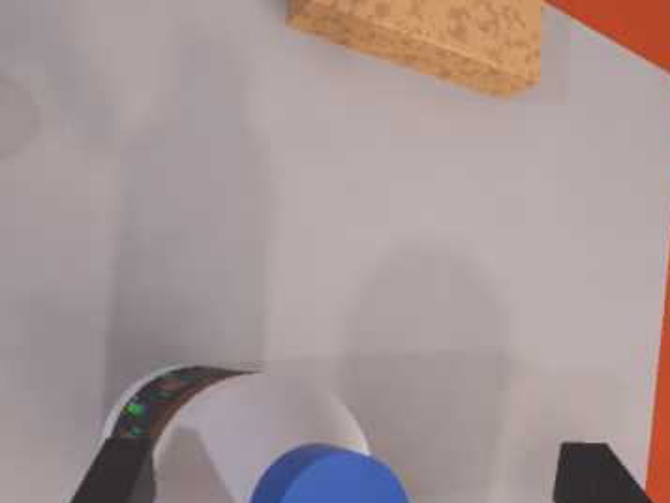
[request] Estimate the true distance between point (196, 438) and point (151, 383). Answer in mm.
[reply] 66 millimetres
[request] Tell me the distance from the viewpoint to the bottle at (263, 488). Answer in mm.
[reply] 129 millimetres
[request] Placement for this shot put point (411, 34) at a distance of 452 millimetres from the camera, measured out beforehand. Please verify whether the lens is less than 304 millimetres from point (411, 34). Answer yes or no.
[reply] No
